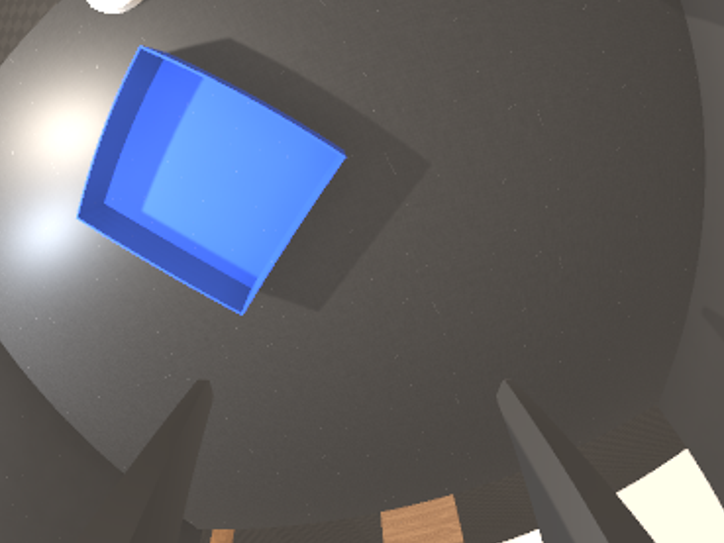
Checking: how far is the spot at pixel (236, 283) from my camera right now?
15.5 in
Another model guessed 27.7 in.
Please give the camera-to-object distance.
15.5 in
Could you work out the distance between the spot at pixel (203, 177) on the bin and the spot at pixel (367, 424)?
17.5 in
